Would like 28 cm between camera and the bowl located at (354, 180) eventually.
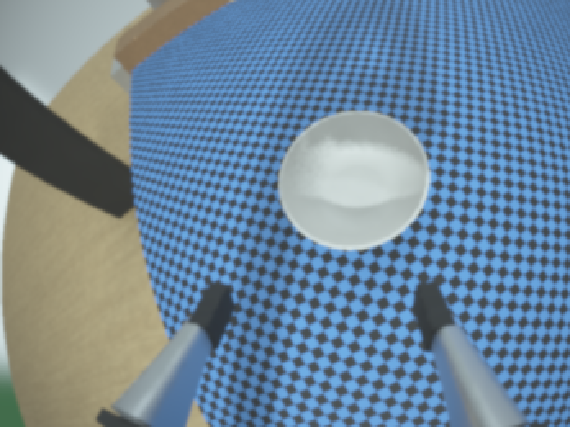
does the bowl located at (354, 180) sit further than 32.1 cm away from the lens no
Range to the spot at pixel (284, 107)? 34.4 cm
